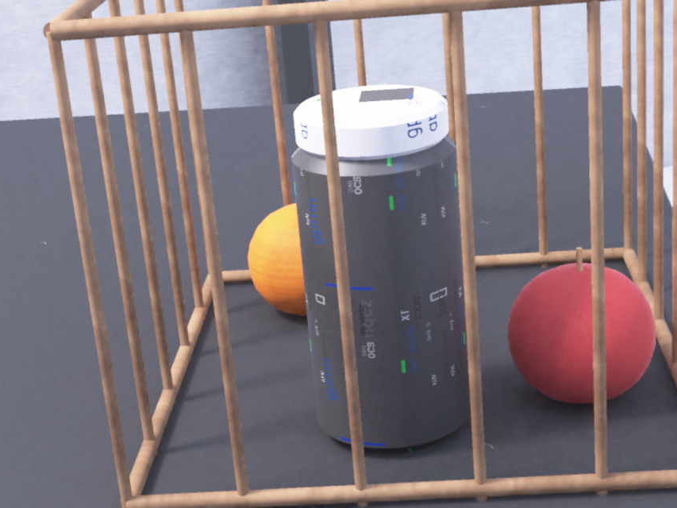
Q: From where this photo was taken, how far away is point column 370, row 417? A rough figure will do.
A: 55 cm
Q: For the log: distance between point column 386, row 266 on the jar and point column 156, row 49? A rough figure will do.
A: 296 cm
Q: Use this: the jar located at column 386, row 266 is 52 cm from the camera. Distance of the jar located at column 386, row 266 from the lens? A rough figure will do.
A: 52 cm
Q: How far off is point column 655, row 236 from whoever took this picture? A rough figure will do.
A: 63 cm
